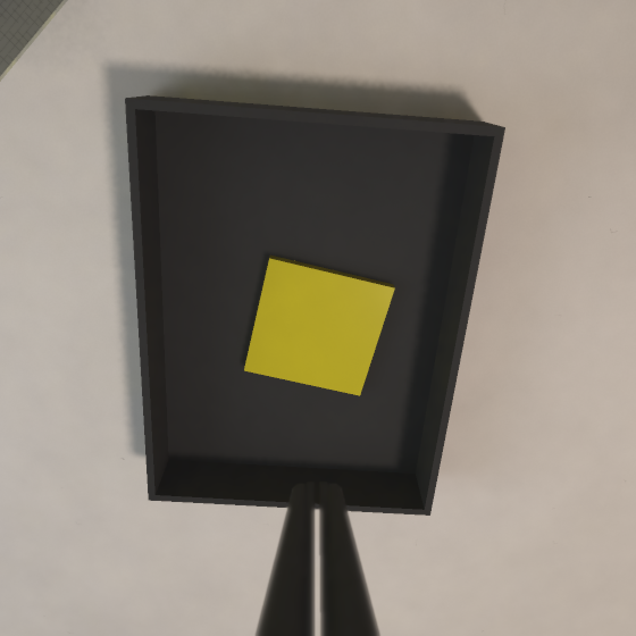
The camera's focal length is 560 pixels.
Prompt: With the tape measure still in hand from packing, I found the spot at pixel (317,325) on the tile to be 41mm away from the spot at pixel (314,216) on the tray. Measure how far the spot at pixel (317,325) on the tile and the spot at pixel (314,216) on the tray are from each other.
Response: I get 41mm.

